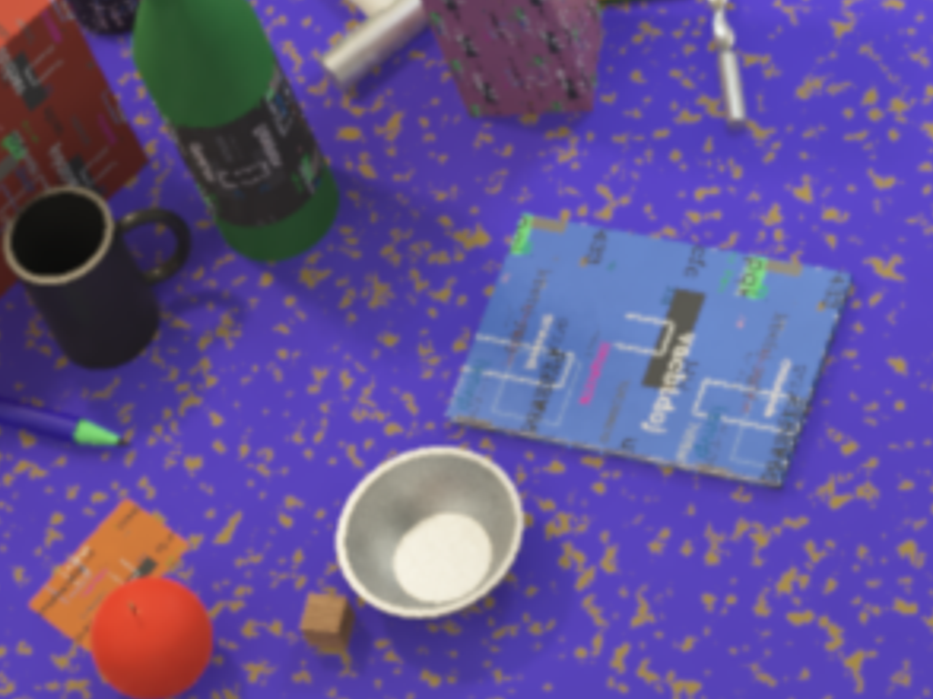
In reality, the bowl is 0.1 m wide.
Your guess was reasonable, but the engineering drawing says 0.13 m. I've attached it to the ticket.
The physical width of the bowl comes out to 0.13 m.
